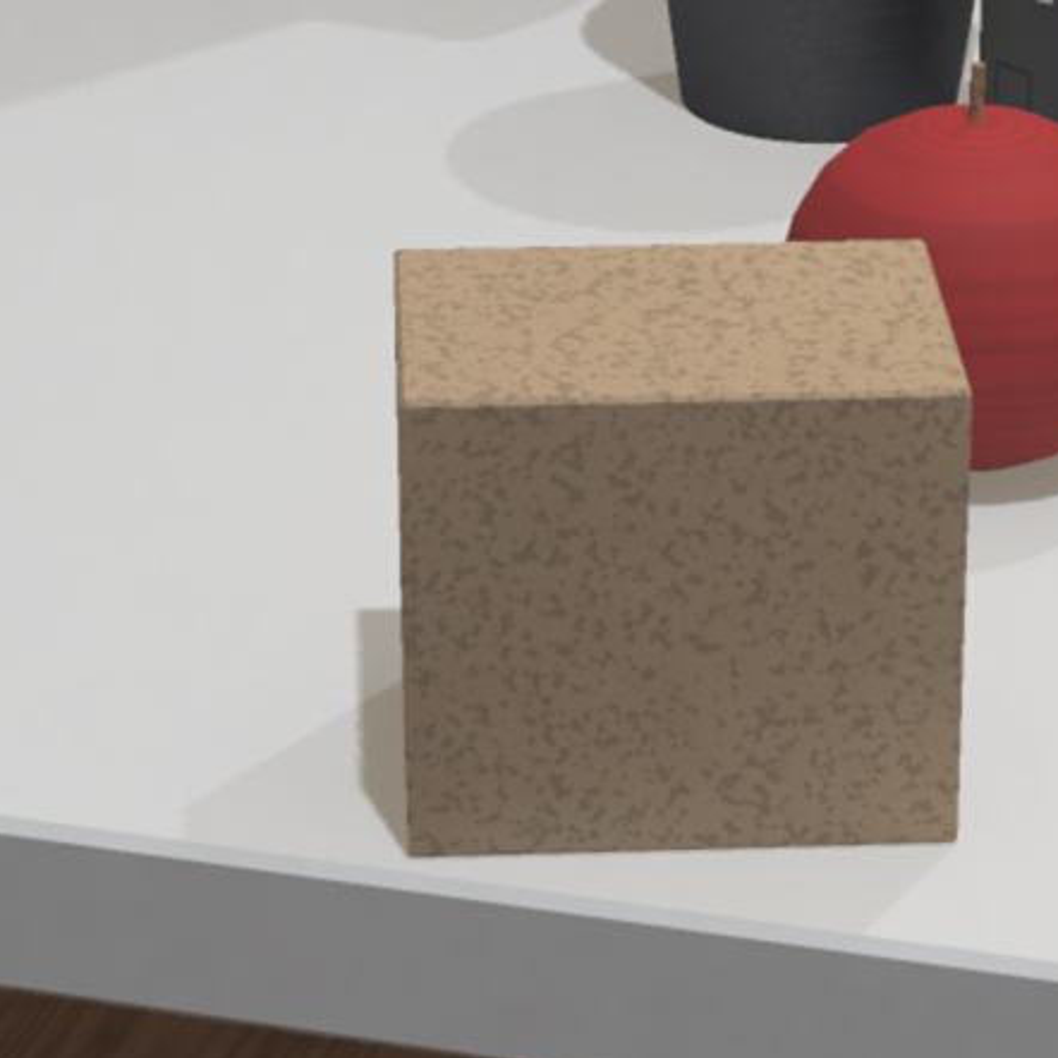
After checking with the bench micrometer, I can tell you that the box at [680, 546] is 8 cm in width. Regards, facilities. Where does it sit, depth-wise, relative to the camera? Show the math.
True span ≈ 8.0 cm (from the question)
Endpoints: (402, 553), (966, 541)
Span in pixels = √((966 - 402)² + (553 - 541)²) = 564 px
Focal length ≈ 4900 px
Distance from the camera = focal length · true span / span in pixels = 4900 · 8.0 / 564 = 69.5 cm
